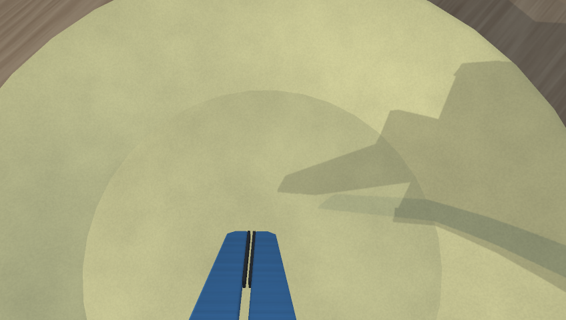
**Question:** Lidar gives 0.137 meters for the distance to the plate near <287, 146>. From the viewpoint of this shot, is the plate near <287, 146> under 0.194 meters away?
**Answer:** yes

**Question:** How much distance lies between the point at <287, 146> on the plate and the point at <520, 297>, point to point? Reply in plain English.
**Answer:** I get 0.092 meters.

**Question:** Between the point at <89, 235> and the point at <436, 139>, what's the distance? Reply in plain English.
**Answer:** It comes to 0.133 meters.

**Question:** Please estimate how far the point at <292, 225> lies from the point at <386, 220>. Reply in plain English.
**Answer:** 0.034 meters

